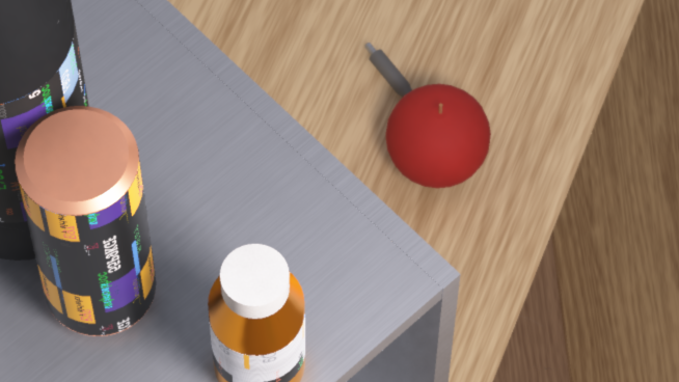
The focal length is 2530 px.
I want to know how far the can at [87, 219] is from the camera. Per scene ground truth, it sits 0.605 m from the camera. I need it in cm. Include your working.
Distance = 60.5 cm (from the question)
So the depth is 60.5 cm.
